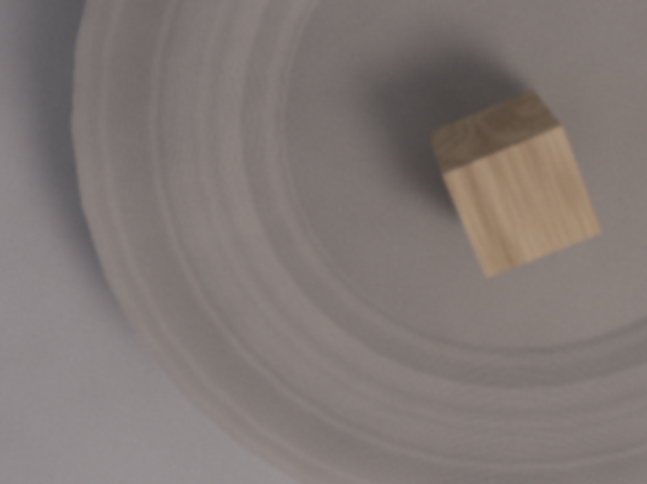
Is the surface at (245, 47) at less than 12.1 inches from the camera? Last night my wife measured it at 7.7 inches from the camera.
yes

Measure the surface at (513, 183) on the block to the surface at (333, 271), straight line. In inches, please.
Straight line: 2.1 inches.

